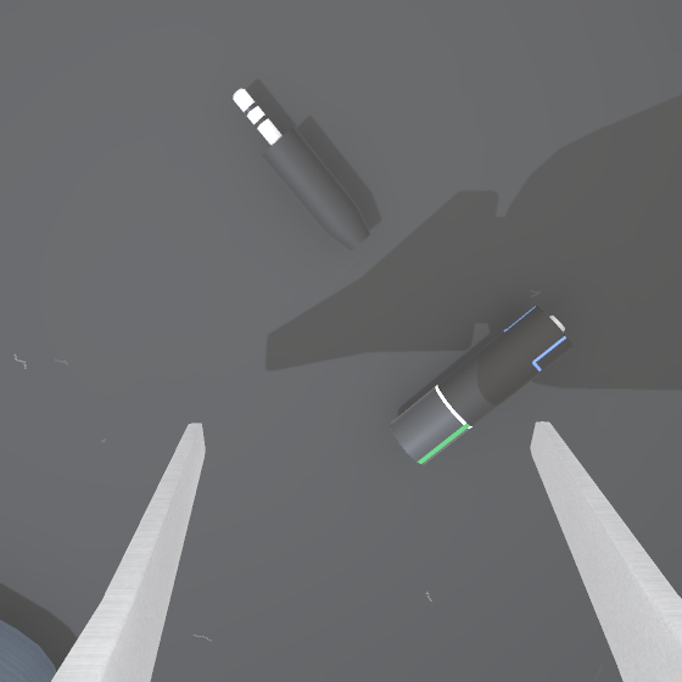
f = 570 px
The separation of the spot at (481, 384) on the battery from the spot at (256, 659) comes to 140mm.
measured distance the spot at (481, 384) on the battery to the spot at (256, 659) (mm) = 140
